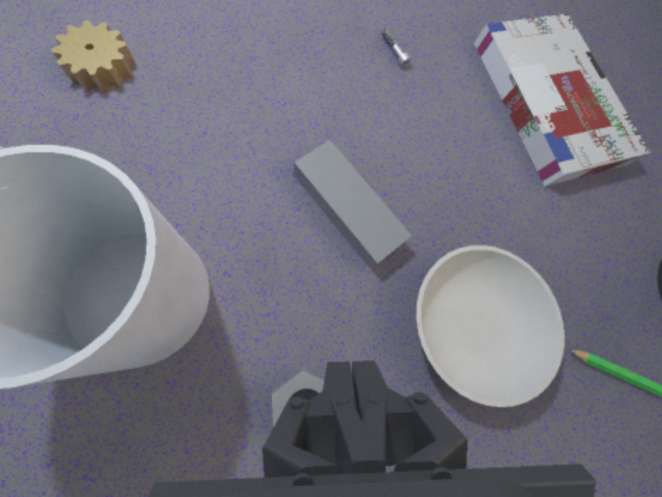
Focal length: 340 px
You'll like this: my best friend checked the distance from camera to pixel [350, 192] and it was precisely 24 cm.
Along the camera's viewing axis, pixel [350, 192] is 24 cm out.
